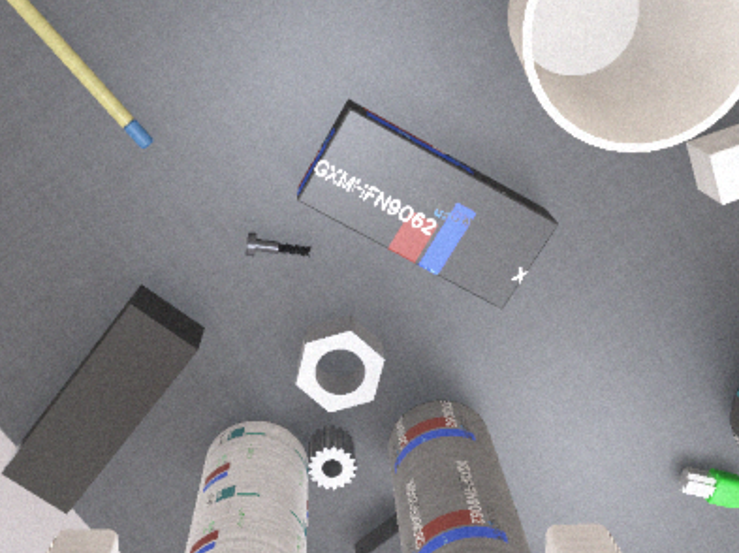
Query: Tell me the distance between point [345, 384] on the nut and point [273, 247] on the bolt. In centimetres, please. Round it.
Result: ~8cm
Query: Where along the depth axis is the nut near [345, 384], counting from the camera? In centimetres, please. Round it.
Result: ~45cm
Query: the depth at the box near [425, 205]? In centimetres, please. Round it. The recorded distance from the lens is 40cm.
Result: 40cm
